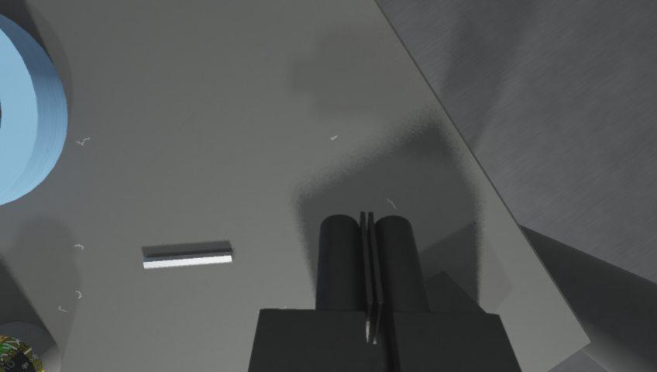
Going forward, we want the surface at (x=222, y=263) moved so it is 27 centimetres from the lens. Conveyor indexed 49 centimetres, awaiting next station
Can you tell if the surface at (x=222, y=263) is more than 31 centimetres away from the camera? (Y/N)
N
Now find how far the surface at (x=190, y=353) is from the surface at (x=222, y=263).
5.9 centimetres
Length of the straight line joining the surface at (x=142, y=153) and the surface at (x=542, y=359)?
27.6 centimetres
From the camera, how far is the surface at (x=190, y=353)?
23.2 centimetres
